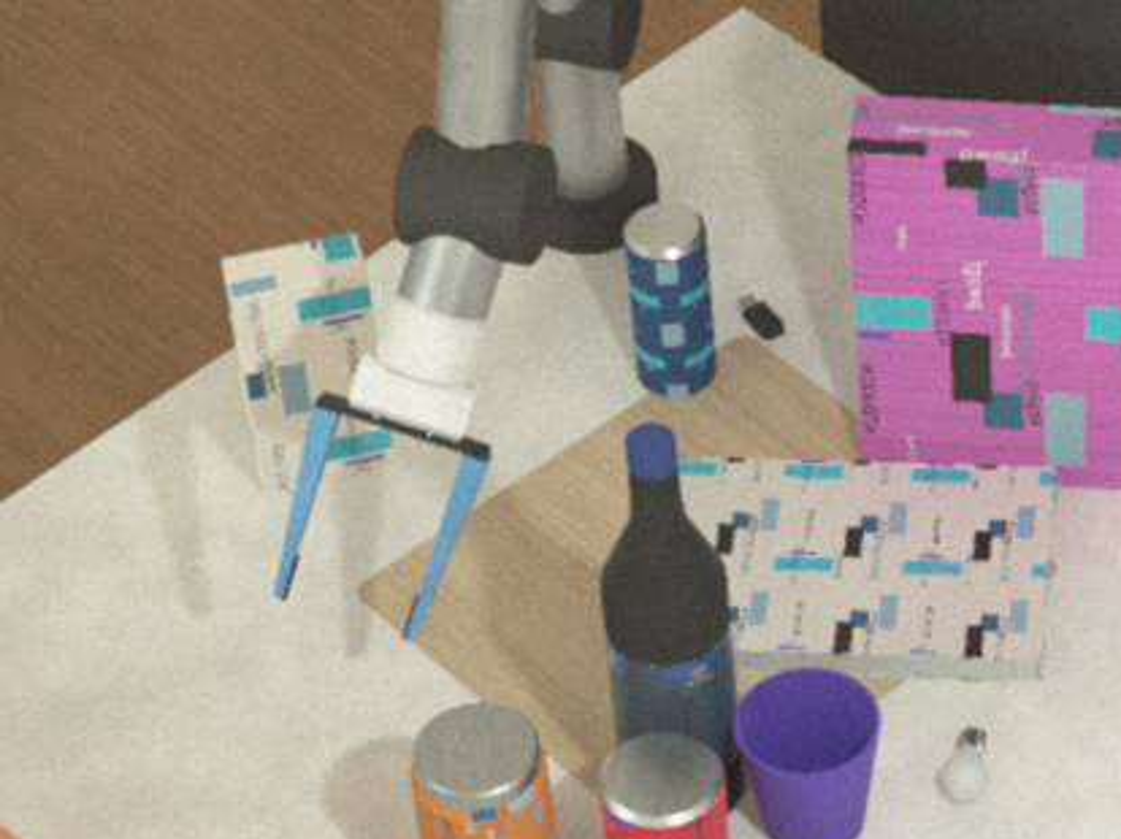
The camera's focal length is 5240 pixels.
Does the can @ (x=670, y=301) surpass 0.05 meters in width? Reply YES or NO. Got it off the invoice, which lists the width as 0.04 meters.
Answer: NO
